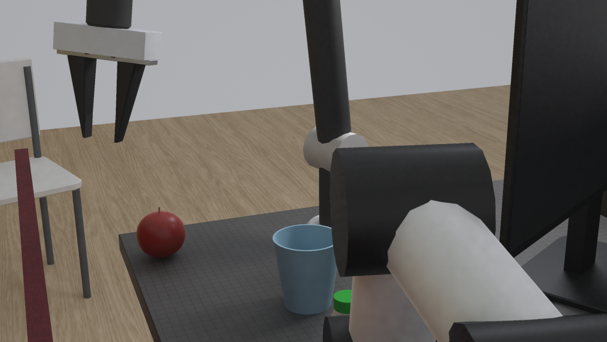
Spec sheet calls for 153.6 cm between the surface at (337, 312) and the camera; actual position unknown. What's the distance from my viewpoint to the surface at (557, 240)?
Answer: 122.2 cm.
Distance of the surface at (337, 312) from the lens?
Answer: 81.9 cm.
